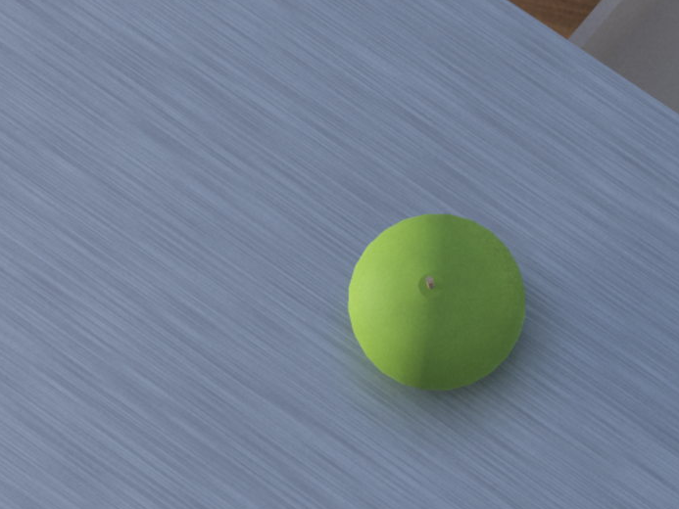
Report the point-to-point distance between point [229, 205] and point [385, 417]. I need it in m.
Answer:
About 0.1 m
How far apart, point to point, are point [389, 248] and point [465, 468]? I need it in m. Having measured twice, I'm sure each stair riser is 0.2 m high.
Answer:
About 0.1 m
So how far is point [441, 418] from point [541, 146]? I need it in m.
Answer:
About 0.1 m
